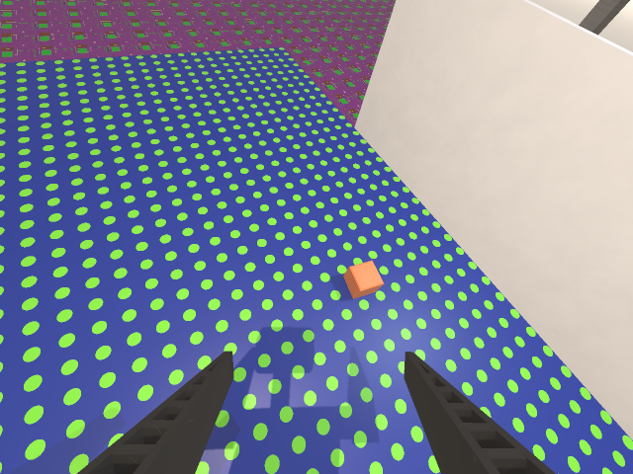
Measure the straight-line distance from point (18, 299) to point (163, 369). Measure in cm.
about 16.2 centimeters
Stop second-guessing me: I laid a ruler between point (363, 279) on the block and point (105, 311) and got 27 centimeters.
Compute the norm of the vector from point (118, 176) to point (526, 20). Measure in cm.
about 75.2 centimeters
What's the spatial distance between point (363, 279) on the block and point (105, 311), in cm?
27 centimeters
